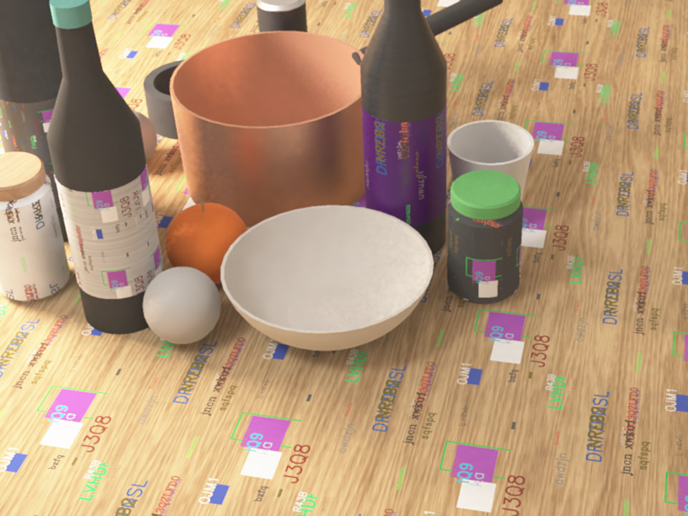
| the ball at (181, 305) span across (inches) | 2.5 |
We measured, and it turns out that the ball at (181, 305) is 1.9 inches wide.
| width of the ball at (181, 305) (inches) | 1.9 |
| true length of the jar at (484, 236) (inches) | 3.5 |
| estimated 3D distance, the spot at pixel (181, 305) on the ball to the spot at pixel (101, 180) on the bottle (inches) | 3.6 |
